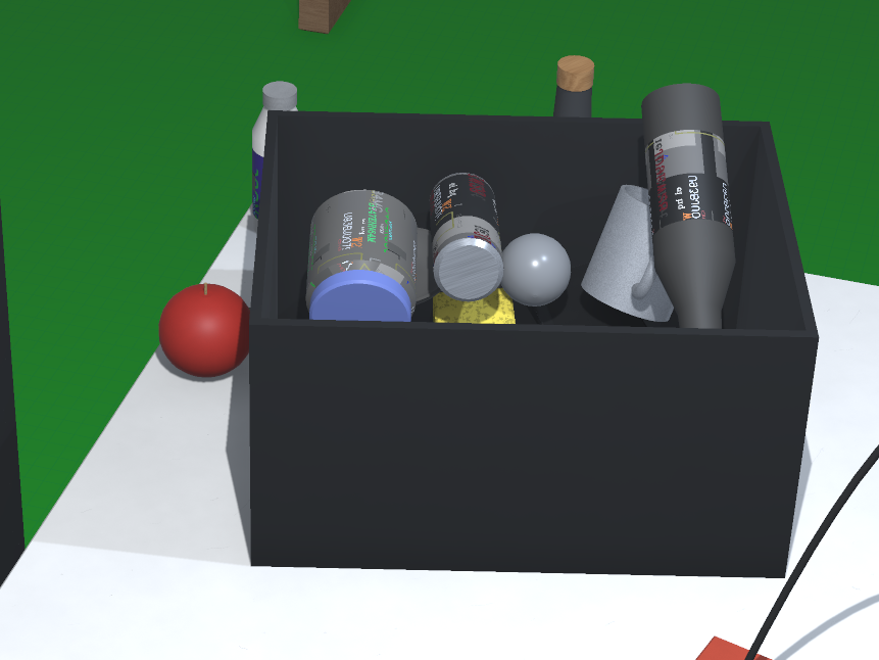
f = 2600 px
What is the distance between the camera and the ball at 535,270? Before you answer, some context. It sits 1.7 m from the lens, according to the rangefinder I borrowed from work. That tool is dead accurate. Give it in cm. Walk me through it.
Distance ≈ 170.0 cm, as given
No estimate is needed, so the answer is 170.0 cm.
